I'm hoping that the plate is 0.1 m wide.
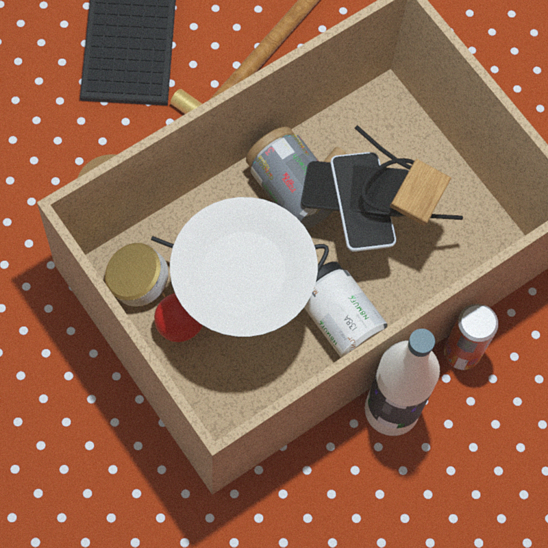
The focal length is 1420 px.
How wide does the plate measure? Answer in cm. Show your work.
Distance ~ 185.6 cm
Edges: (170, 266), (316, 266)
Apparent size = 316 - 170 = 146 px
Real size = distance * apparent size / focal length = 185.6 * 146 / 1420 = 19.1 cm
